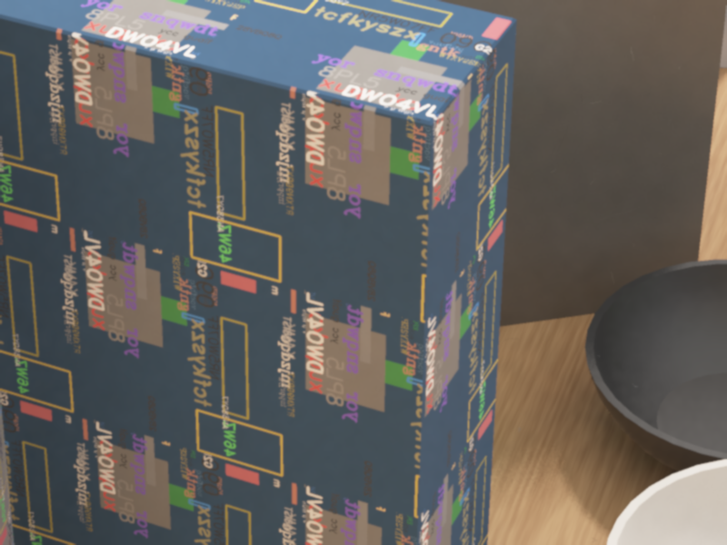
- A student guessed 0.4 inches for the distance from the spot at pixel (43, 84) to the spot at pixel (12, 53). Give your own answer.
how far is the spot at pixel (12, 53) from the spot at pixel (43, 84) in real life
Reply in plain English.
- Straight-line distance, the spot at pixel (43, 84) to the spot at pixel (12, 53): 0.5 inches.
